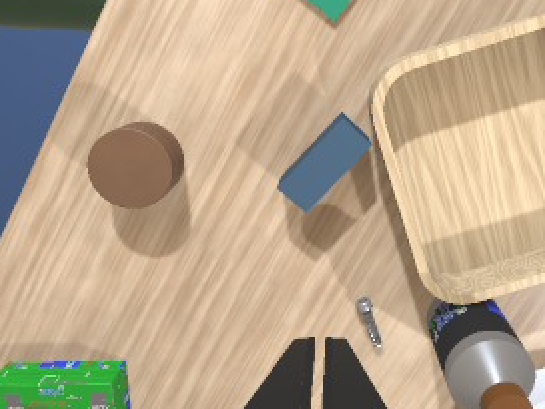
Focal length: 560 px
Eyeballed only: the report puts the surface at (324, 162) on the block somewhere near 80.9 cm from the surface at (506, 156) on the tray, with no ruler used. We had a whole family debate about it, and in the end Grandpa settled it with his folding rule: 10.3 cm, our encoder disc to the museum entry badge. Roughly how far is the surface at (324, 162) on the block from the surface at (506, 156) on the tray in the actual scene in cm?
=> About 14 cm.
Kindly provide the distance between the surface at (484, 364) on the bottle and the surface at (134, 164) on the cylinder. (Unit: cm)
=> Close to 26.5 cm.
